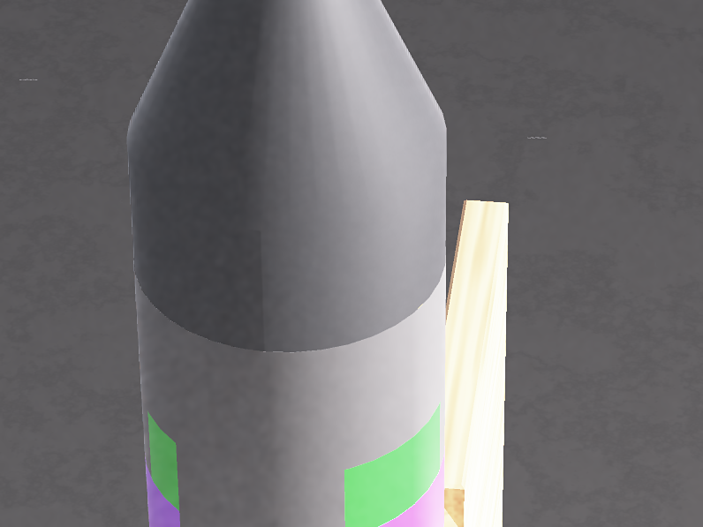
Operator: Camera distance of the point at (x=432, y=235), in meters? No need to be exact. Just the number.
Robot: 0.88
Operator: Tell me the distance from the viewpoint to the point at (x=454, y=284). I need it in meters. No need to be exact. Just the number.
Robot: 1.14
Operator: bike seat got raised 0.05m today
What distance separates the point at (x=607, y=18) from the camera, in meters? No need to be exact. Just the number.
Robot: 2.15
